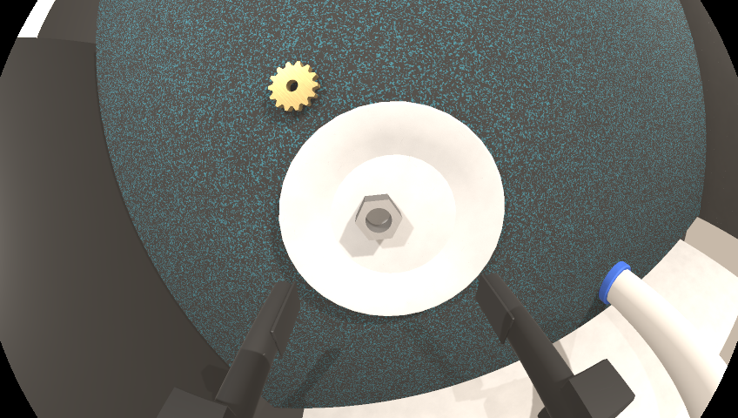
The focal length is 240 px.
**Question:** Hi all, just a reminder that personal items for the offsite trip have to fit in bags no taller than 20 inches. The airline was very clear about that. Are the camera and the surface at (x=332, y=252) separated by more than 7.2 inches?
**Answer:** Yes

